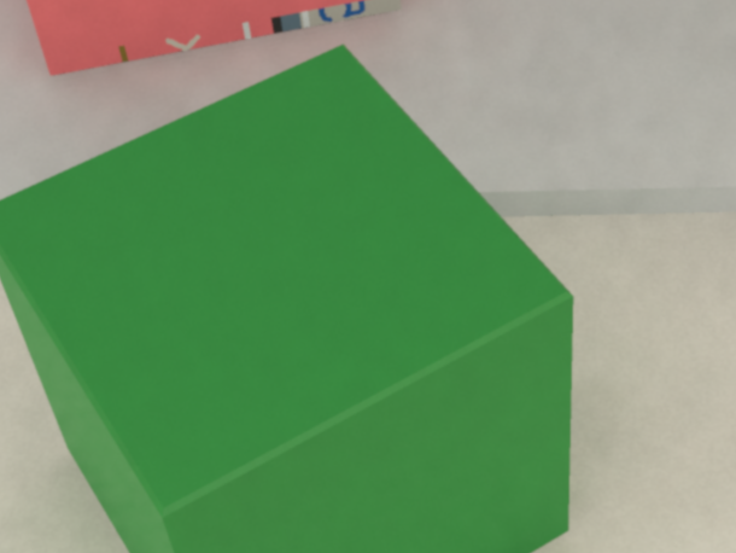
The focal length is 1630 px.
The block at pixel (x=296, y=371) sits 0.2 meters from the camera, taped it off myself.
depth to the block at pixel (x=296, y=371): 0.2 meters
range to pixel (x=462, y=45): 0.31 meters
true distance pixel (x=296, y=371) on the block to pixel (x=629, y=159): 0.11 meters
